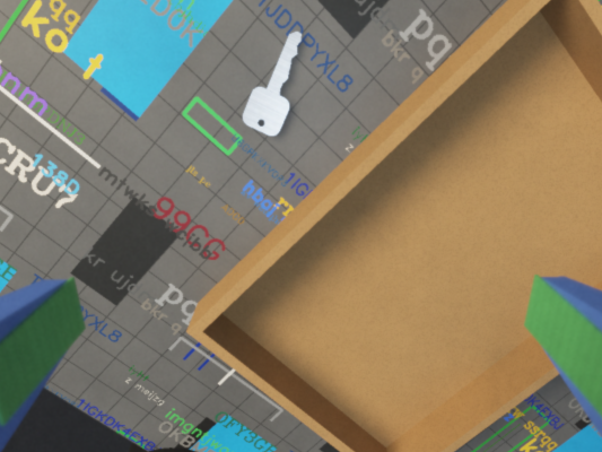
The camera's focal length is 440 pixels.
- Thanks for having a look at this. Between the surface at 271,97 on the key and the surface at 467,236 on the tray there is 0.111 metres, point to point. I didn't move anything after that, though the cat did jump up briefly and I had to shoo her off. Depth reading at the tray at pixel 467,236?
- 0.211 metres
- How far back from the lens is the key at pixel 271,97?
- 0.189 metres
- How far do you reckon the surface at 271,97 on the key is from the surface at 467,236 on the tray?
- 0.111 metres
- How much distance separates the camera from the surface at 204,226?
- 0.207 metres
